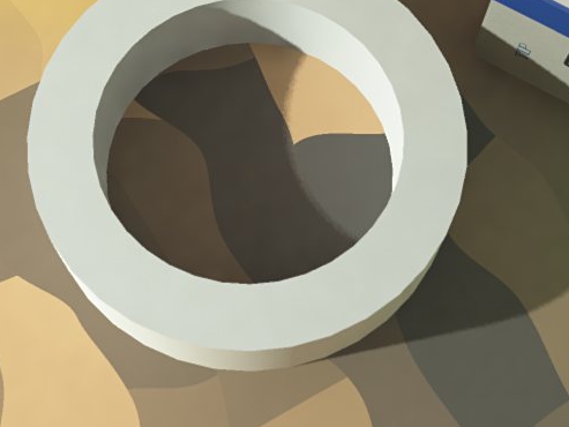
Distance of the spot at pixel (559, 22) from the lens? About 26.5 centimetres
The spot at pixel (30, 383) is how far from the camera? About 26.9 centimetres
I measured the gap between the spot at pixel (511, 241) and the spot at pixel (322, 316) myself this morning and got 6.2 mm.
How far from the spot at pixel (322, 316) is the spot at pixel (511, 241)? That 6.2 mm doesn't fit this picture. I'd estimate 6.2 centimetres.
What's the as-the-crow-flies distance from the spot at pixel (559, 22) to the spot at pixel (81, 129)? About 12 centimetres
